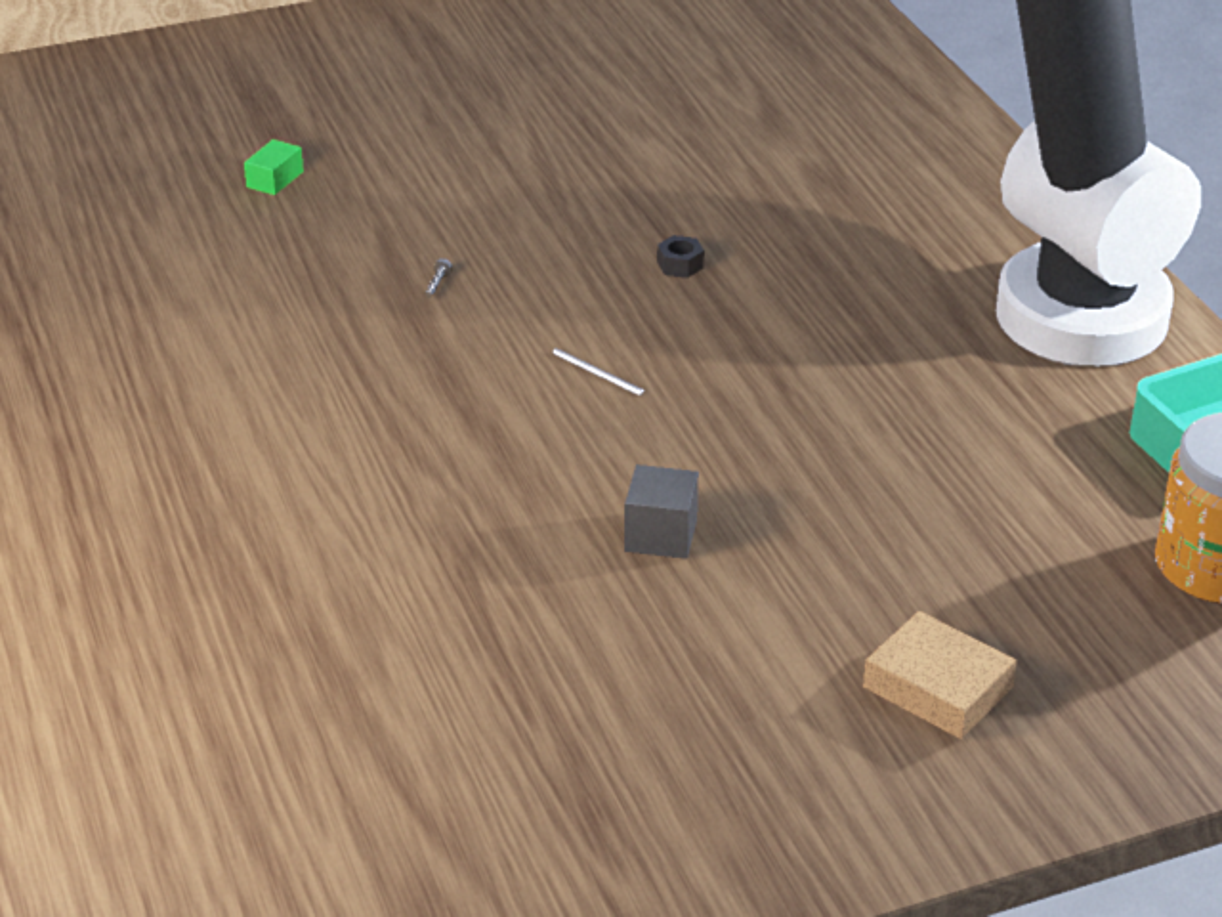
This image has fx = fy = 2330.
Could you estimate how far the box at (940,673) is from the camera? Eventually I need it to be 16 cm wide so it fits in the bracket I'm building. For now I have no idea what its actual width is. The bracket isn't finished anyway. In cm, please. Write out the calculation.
Actual size ≈ 7.7 cm
Edge pixels: (882, 644), (996, 703)
Apparent size = √((996 − 882)² + (703 − 644)²) = 128 px
Depth = focal length × actual size ÷ apparent size = 2330 × 7.7 ÷ 128 = 140.2 cm
